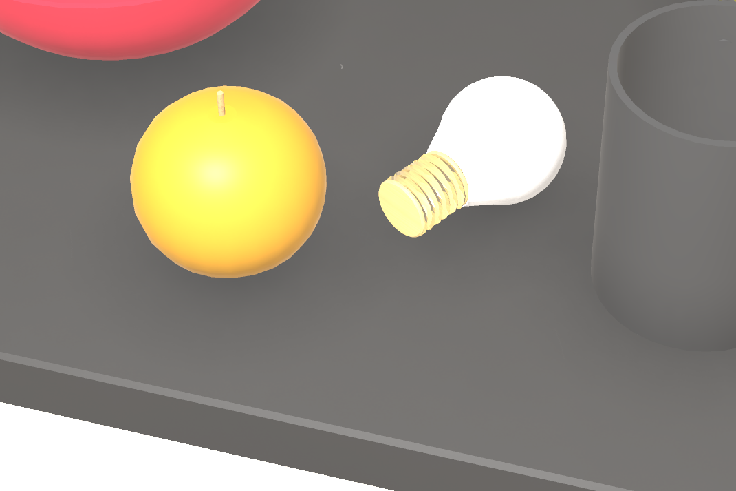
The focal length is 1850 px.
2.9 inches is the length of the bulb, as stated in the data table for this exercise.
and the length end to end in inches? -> It's 2.9 inches.
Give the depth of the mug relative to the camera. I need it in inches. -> 25.1 inches from the camera.
